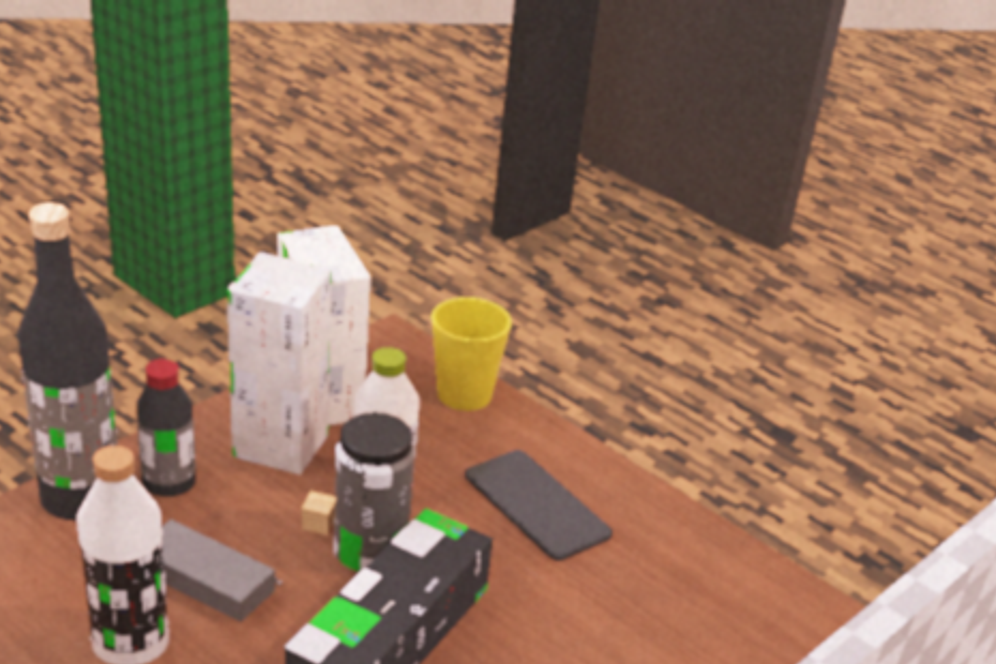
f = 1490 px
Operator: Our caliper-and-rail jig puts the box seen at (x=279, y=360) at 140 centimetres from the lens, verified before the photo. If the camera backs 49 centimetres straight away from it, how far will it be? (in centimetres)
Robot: 189 centimetres
